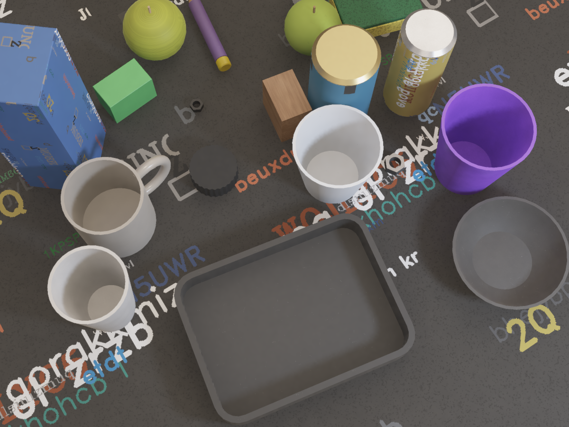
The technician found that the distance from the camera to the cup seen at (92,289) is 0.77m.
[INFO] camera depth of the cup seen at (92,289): 0.77m
